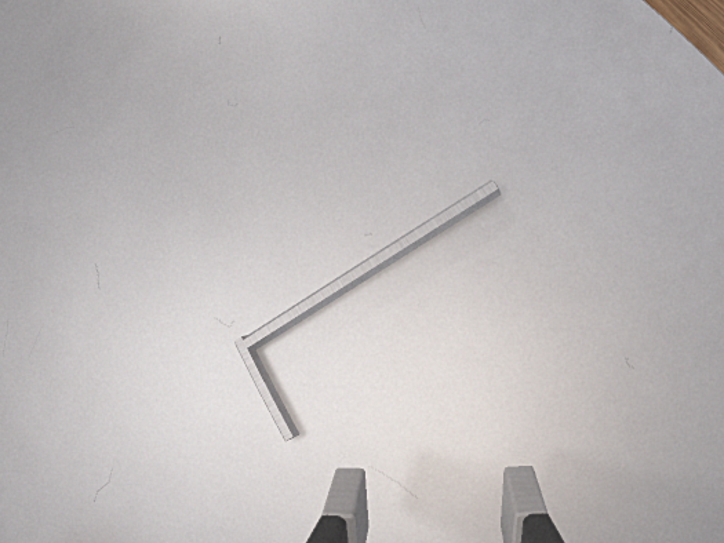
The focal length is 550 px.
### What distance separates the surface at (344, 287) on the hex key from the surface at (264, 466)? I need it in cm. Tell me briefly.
About 4.8 centimetres, straight-line.

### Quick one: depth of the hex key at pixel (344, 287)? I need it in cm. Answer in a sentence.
The camera is 12.5 centimetres from the hex key at pixel (344, 287).

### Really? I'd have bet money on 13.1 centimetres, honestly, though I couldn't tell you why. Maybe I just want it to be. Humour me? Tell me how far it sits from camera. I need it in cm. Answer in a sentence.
The camera is 12.5 centimetres from the hex key at pixel (344, 287).

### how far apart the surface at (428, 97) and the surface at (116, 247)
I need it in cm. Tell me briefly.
Roughly 9.6 centimetres.

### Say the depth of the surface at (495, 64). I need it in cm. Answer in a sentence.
It's roughly 12.7 centimetres from the lens.

